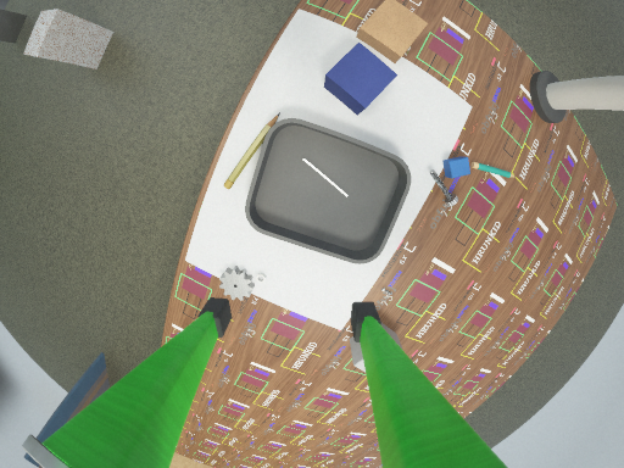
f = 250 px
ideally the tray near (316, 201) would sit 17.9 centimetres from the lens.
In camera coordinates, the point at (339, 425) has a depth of 48.7 centimetres.
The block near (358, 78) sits 21.8 centimetres from the camera.
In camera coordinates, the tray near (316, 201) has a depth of 31.2 centimetres.
